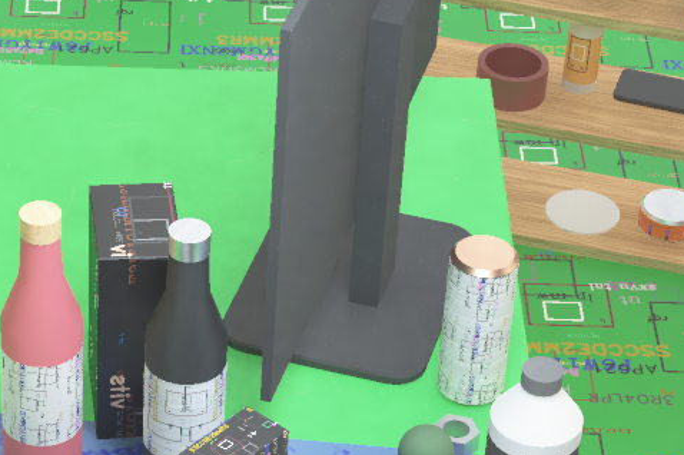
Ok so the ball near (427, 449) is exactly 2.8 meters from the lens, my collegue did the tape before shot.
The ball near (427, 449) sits 2.8 meters from the camera.
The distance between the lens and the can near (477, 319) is 2.9 meters.
